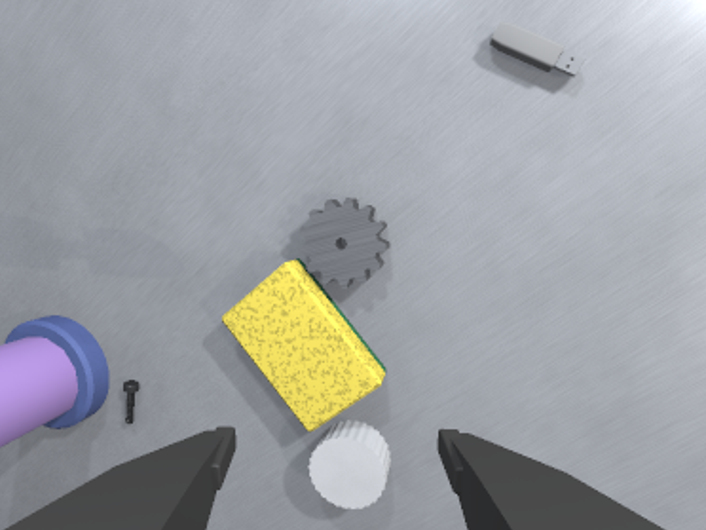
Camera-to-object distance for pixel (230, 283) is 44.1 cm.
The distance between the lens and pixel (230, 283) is 44.1 cm.
